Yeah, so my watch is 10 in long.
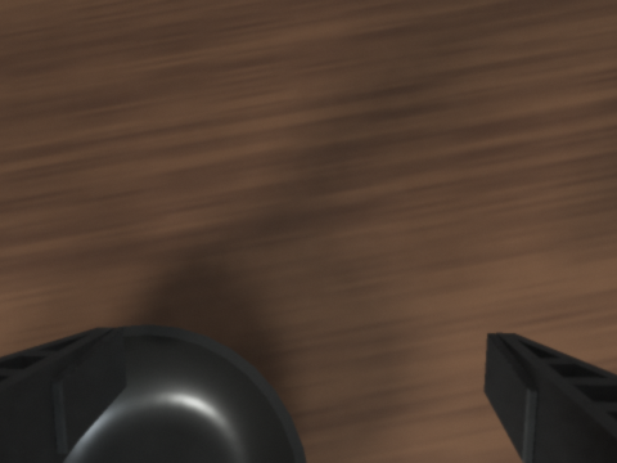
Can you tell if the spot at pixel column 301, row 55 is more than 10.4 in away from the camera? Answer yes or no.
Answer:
No.
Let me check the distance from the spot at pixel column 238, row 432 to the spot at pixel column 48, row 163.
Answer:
The Euclidean distance from the spot at pixel column 238, row 432 to the spot at pixel column 48, row 163 measures 4.9 in.
